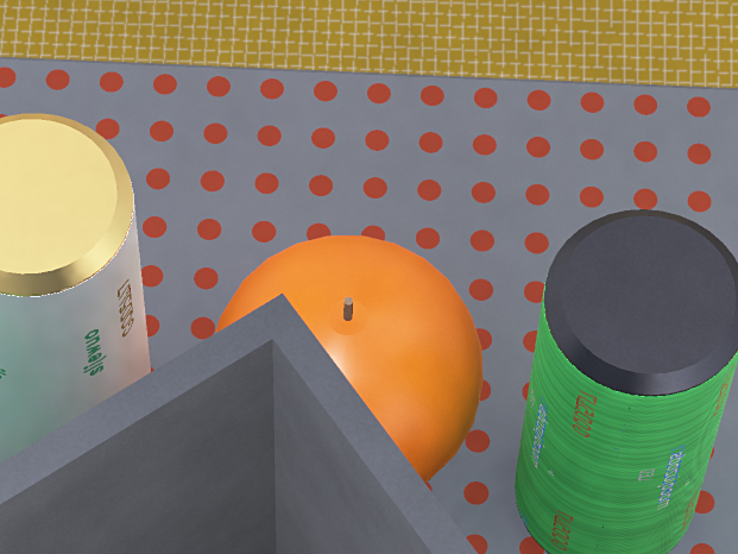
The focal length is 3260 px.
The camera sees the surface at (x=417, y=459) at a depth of 90.5 centimeters.
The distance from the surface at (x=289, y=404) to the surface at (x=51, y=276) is 10.8 centimeters.
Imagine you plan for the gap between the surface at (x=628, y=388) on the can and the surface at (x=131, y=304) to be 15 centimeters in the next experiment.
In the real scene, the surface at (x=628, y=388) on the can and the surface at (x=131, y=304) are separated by 14.1 centimeters, point to point.
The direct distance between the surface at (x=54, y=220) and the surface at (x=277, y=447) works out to 9.8 centimeters.
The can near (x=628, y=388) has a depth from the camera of 82.3 centimeters.
